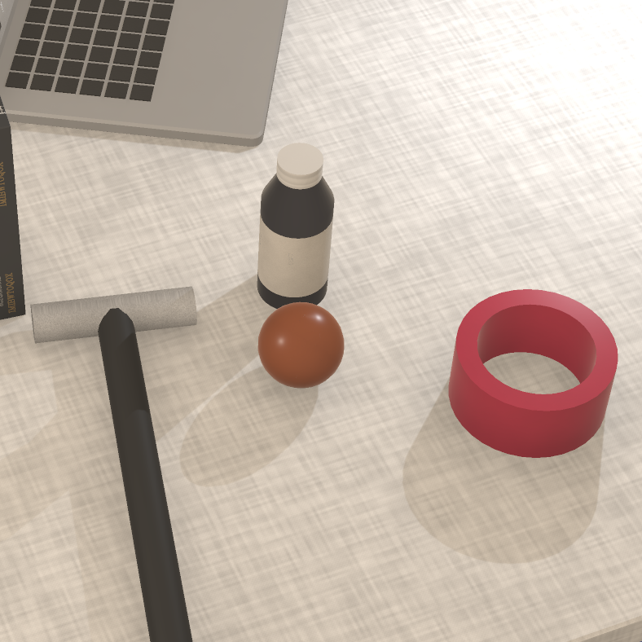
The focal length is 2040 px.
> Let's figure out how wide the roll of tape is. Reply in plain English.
I'd estimate 0.1 m.
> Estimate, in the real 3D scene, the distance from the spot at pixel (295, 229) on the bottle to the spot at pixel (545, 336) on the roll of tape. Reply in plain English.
roughly 0.18 m
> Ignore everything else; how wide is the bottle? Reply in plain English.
Around 0.05 m, I'd say.
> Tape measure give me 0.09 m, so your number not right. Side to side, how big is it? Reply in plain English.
0.09 m wide.
